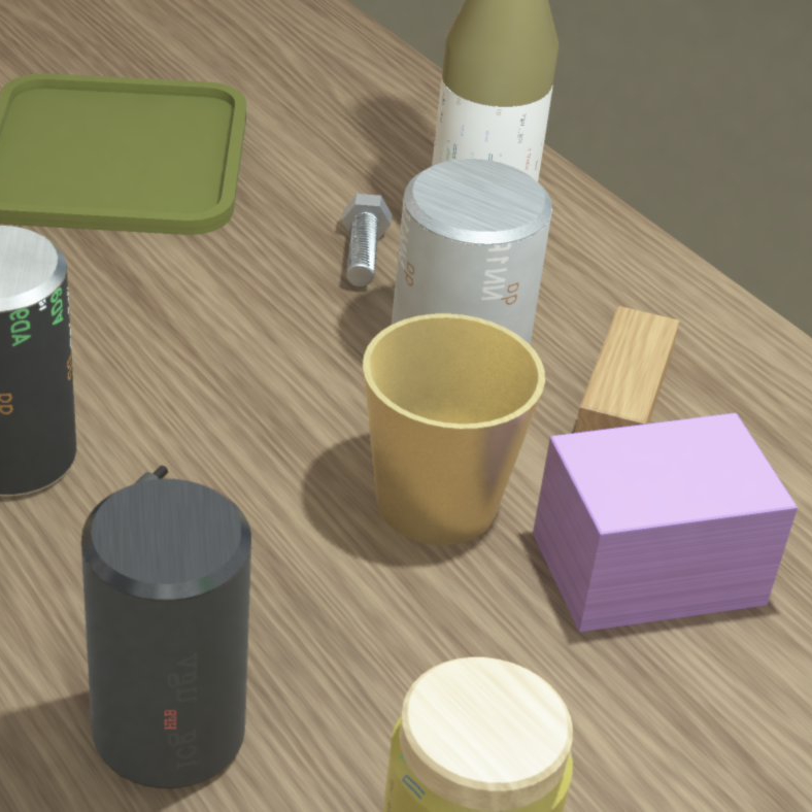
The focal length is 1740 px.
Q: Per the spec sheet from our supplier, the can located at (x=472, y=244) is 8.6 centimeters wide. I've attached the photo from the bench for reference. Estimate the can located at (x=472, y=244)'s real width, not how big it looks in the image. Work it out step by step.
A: Physical size = 8.6 cm (your figure)
Answer: 8.6 cm
